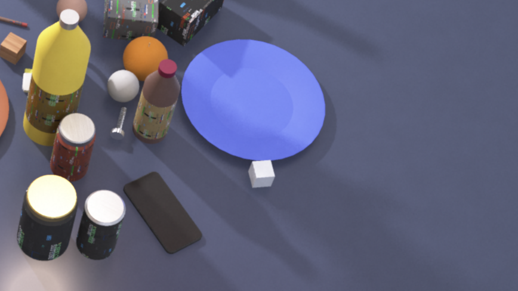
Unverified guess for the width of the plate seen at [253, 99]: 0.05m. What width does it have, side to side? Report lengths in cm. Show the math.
Distance ≈ 276.1 cm
Opposite edges: (188, 67), (318, 132)
Apparent size = √((318 - 188)² + (132 - 67)²) = 145 px
Focal length ≈ 1530 px
Actual size = distance · apparent size / focal length = 276.1 · 145 / 1530 = 26.2 cm
